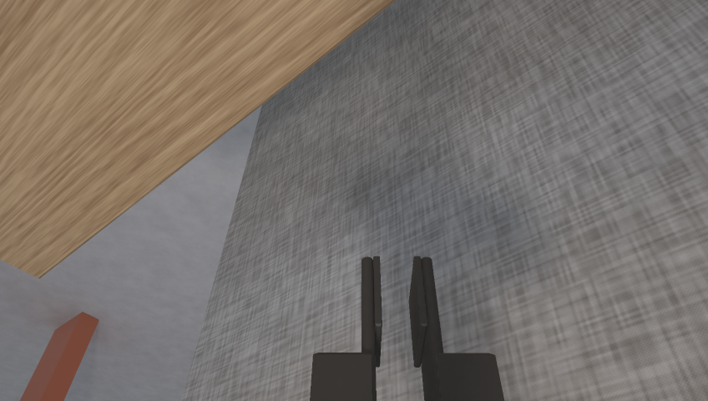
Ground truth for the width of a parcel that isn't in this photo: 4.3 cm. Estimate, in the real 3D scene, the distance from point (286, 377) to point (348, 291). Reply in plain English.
That's roughly 8.6 cm.
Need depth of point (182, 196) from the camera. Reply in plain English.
Close to 162.7 cm.
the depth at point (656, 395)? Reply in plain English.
Roughly 23.9 cm from the viewpoint.
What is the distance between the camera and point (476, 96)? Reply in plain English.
I'd estimate 47.2 cm.
